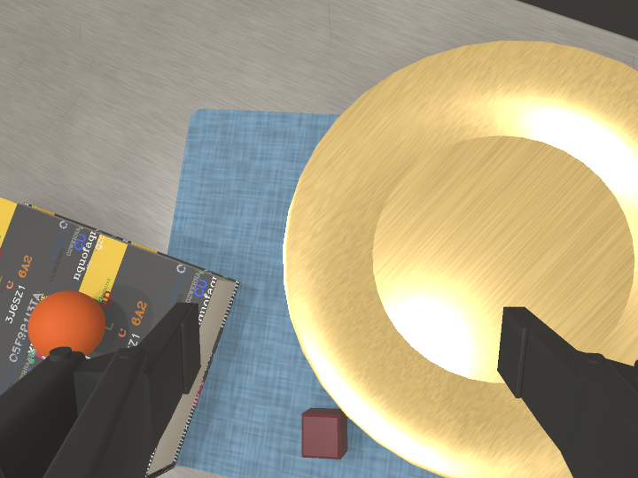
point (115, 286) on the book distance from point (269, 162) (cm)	12.2
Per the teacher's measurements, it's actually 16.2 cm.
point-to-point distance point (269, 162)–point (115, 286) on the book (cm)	16.2
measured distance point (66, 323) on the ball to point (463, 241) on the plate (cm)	29.6
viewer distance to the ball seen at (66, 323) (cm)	38.2
